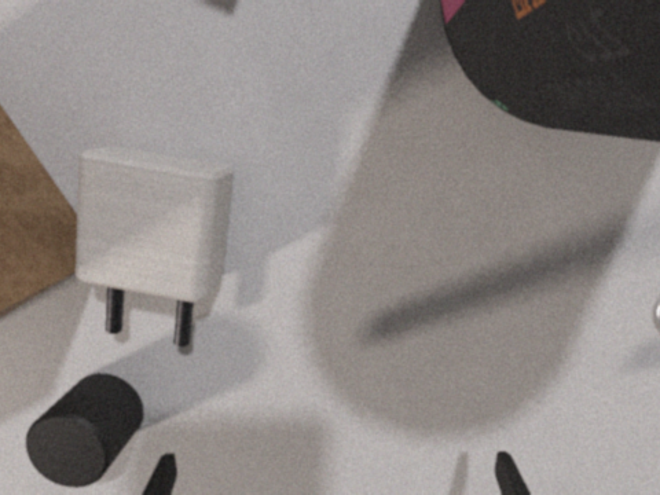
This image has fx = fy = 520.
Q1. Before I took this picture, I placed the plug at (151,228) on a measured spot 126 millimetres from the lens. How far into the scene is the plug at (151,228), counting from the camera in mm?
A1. 126 mm

